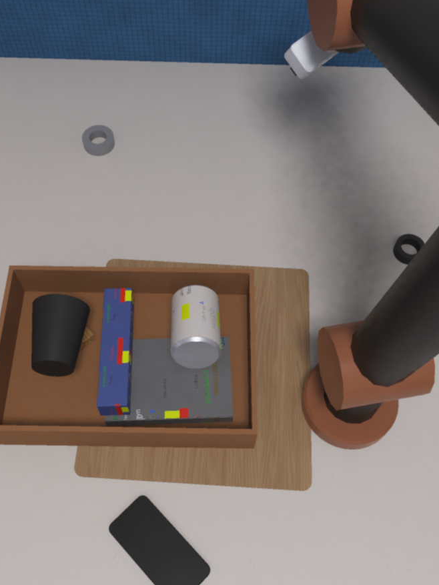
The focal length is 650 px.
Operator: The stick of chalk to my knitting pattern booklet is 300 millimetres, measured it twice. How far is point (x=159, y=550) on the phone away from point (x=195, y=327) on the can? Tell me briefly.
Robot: Point (x=159, y=550) on the phone and point (x=195, y=327) on the can are 307 millimetres apart.
